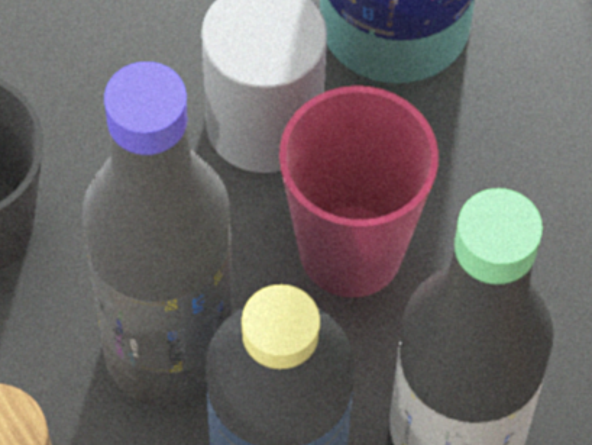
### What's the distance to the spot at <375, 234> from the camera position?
around 95.5 centimeters

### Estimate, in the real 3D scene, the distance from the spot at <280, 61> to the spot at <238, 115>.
around 3.8 centimeters

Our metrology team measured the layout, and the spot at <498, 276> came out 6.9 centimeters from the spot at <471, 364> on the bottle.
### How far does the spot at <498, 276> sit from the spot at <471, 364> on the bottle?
6.9 centimeters

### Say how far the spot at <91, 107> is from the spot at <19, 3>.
around 7.7 centimeters

